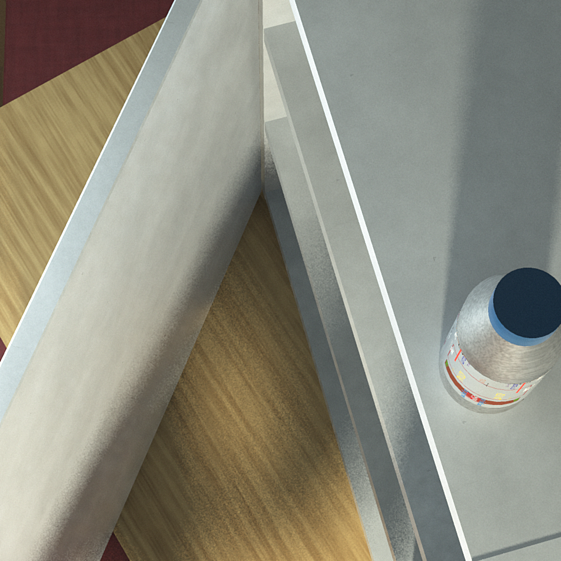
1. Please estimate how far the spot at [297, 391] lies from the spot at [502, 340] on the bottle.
570 millimeters
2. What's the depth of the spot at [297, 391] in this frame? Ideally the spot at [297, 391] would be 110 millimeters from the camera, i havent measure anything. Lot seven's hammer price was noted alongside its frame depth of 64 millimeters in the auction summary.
1104 millimeters
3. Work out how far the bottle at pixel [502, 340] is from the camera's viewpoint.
543 millimeters
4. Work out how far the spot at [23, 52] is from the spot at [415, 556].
594 millimeters
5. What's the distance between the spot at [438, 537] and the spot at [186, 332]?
352 millimeters
